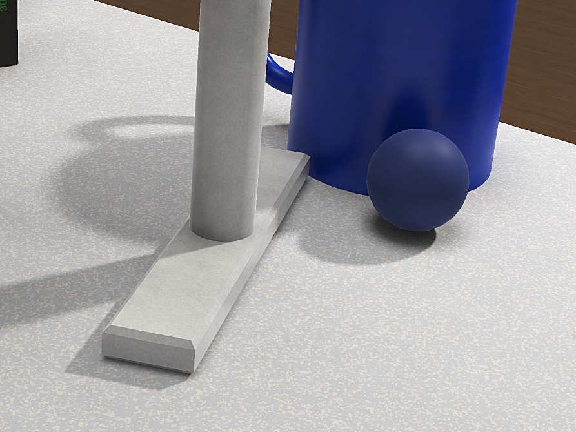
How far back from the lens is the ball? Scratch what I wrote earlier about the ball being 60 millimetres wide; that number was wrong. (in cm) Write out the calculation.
Physical size ≈ 3.9 cm
Edges: (366, 179), (468, 179)
Size in the image = 468 - 366 = 102 px
Focal length ≈ 1290 px
Distance = focal length × physical size / size in the image = 1290 × 3.9 / 102 = 49.3 cm
